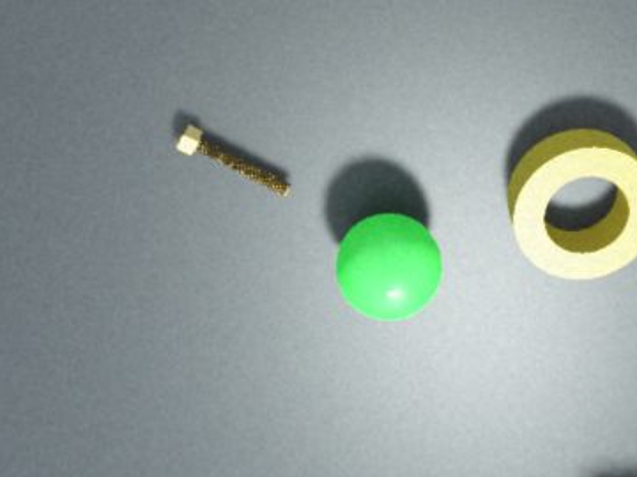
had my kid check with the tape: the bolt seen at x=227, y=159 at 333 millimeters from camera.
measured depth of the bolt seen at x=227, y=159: 333 millimeters
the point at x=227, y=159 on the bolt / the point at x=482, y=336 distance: 129 millimeters
